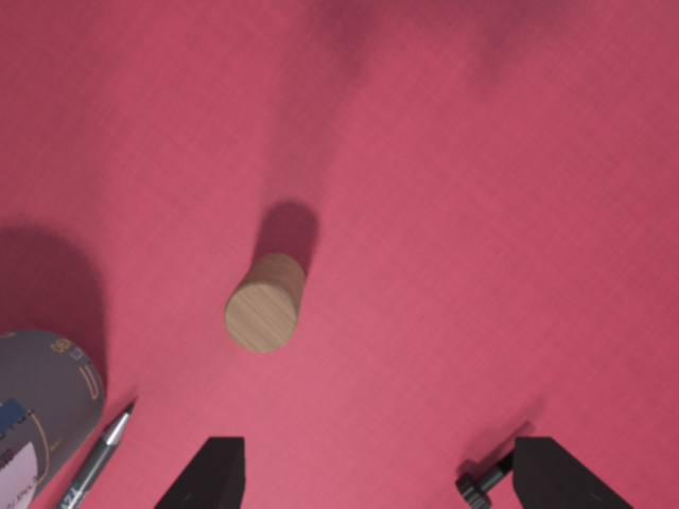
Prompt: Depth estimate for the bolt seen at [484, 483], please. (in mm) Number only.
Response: 257

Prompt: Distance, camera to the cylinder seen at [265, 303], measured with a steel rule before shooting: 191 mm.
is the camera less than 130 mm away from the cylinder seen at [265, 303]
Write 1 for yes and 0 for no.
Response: 0

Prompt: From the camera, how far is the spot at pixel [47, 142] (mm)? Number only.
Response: 235

